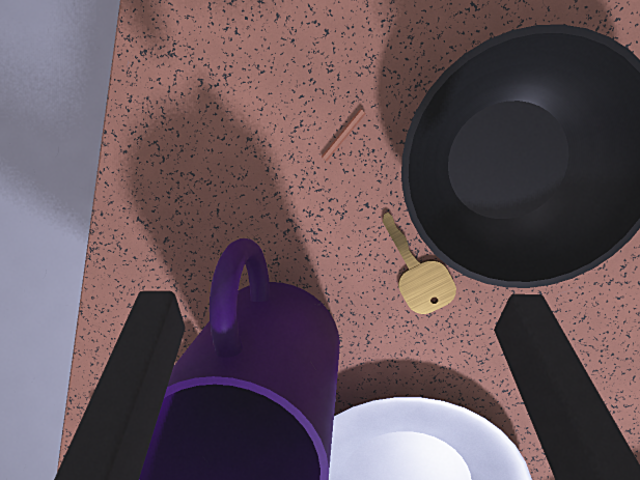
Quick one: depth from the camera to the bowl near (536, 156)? 19.1 cm
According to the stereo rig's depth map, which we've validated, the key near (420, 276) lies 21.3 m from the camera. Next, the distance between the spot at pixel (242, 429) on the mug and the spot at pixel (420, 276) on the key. 12.3 cm
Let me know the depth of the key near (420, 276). I think there's been a mix-up: it looks like 21.3 cm, not 21.3 m.
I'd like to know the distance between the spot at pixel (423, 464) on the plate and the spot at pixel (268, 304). 14.4 cm
